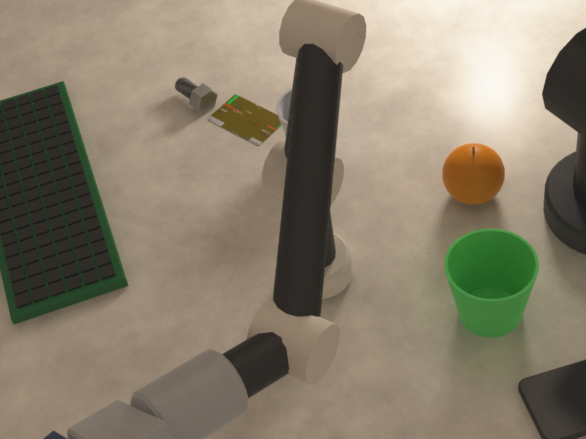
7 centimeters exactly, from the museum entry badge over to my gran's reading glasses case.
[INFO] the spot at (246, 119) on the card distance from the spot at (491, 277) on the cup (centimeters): 39.1
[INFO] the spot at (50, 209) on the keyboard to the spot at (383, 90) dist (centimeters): 43
